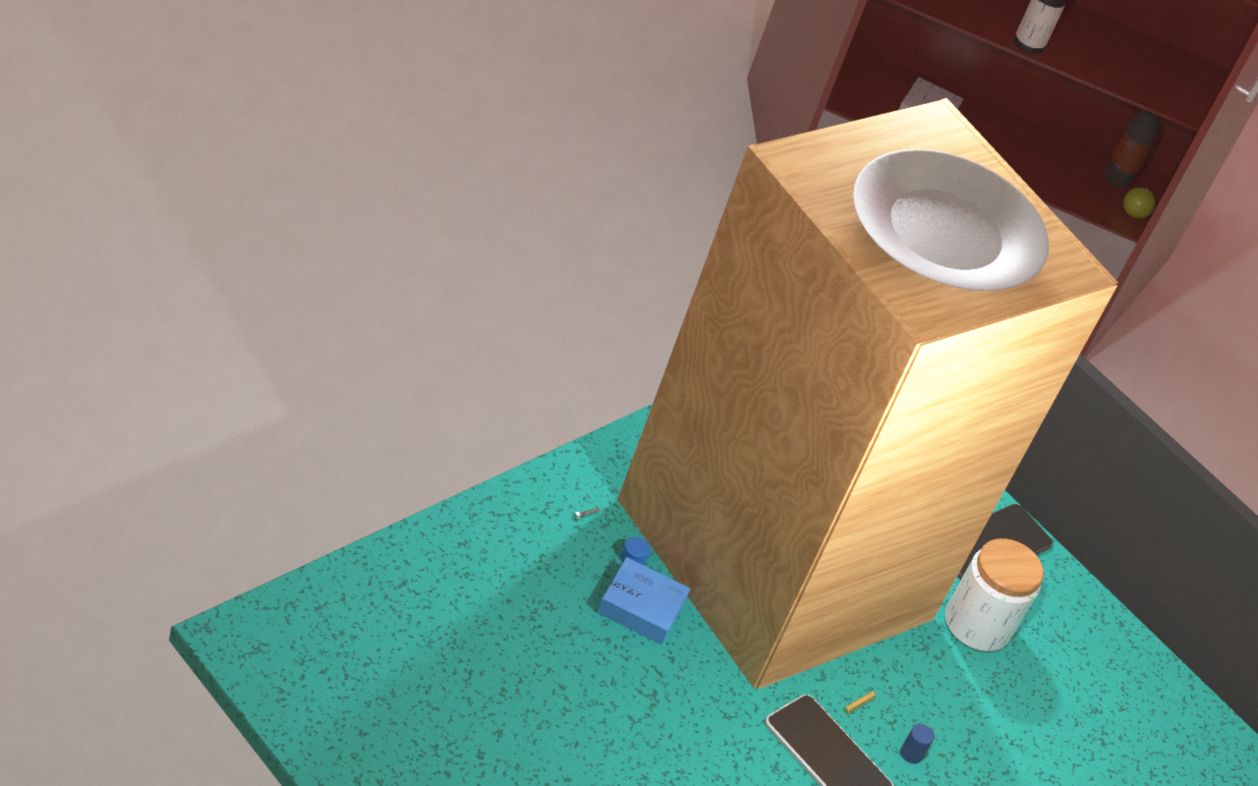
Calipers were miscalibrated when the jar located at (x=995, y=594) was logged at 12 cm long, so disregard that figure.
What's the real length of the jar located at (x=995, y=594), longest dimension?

14 cm

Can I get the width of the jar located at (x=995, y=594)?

8 cm

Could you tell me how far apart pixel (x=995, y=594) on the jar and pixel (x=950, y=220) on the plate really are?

54 cm

